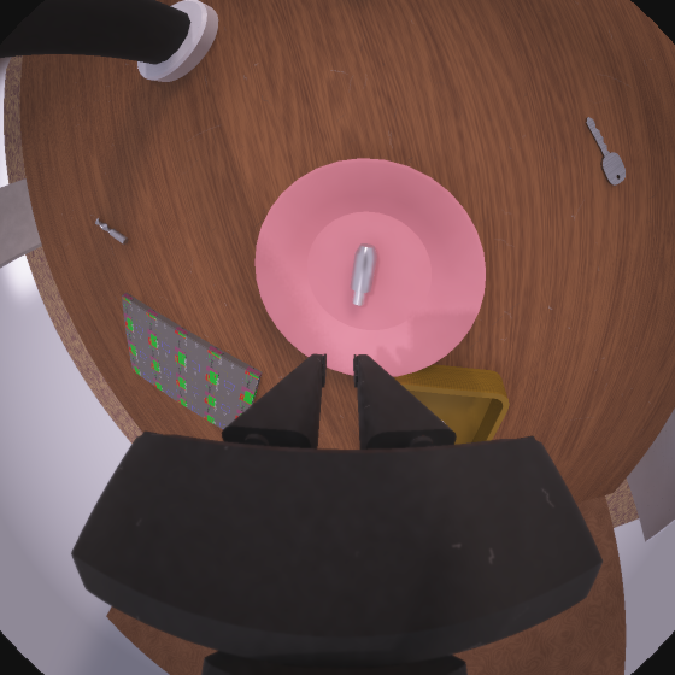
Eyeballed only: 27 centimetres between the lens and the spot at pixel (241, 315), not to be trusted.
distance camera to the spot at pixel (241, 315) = 26.8 centimetres
